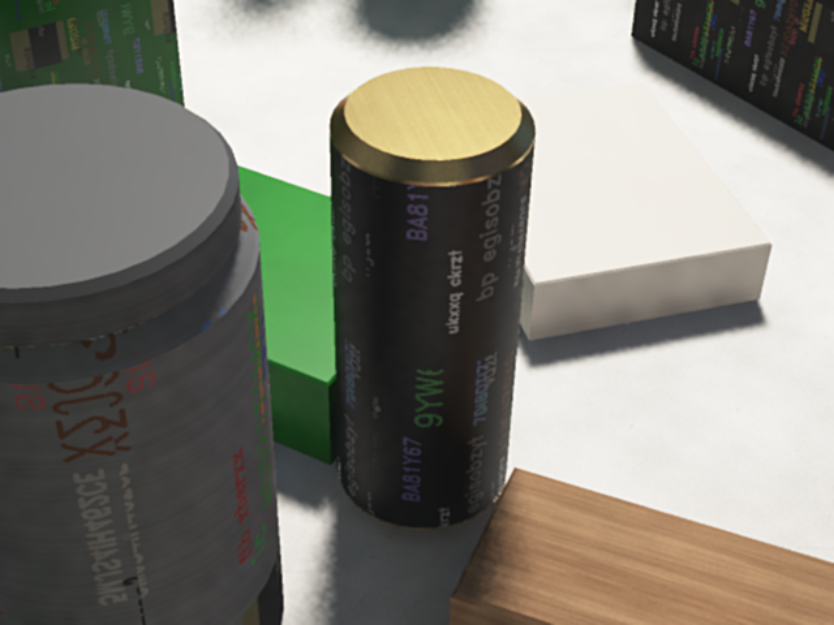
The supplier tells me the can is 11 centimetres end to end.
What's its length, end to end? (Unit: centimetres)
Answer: 11 centimetres
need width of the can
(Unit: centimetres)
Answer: 4 centimetres
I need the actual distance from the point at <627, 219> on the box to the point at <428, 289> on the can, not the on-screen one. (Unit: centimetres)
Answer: 13 centimetres
